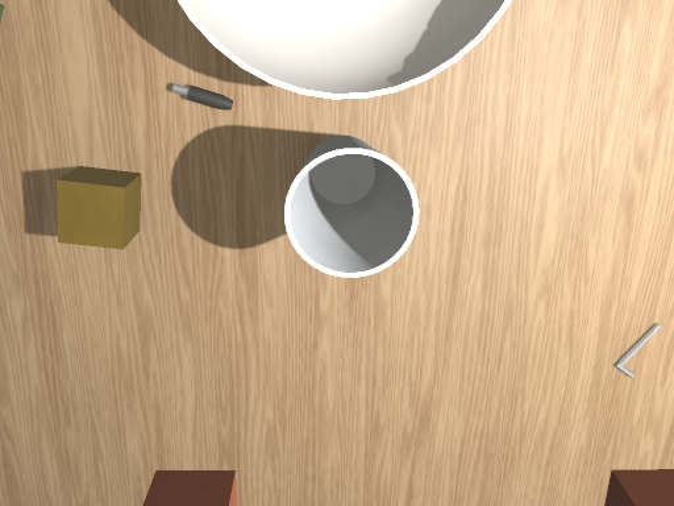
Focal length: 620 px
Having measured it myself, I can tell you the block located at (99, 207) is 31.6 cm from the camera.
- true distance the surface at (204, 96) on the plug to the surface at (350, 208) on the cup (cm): 9.7
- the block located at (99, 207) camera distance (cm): 31.6
